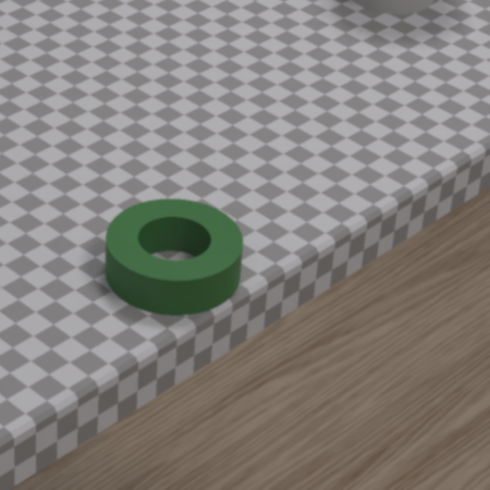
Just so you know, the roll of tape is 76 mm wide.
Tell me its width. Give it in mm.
The answer is 76 mm.
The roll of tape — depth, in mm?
967 mm from the camera.
